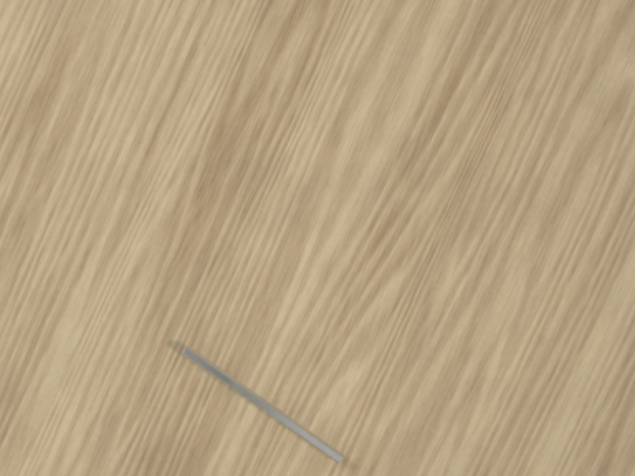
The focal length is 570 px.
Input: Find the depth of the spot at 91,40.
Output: 214 millimetres.
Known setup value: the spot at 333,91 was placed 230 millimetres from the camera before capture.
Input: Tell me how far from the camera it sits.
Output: 230 millimetres.
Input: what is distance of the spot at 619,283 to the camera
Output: 242 millimetres.
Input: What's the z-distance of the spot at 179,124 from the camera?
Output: 219 millimetres.
